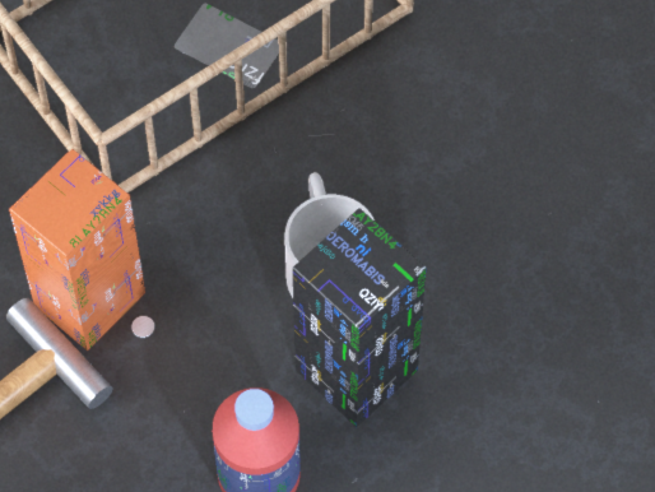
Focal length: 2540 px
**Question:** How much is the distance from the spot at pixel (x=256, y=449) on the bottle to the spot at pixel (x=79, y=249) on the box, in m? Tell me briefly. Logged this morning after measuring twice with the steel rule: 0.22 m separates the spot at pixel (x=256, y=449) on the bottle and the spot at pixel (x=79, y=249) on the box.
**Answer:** I get 0.22 m.

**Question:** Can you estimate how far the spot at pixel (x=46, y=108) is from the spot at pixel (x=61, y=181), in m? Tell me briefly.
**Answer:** Straight line: 0.24 m.

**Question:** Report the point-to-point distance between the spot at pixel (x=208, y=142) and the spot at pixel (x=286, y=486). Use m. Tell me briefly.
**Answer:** It comes to 0.36 m.

